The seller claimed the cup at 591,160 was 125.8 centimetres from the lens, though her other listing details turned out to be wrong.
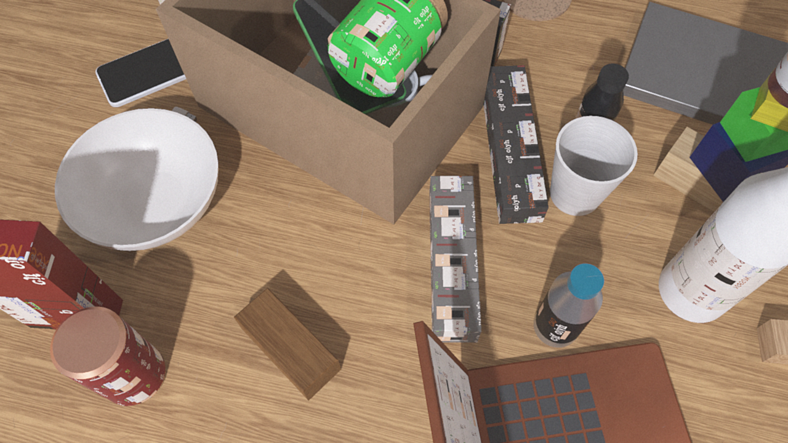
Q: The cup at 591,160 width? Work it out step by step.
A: Depth ≈ 74.8 cm
Edges: (551, 197), (620, 125)
Apparent size = √((620 − 551)² + (197 − 125)²) = 100 px
Focal length ≈ 670 px
Physical size = depth × apparent size ÷ focal length = 74.8 × 100 ÷ 670 = 11.2 cm
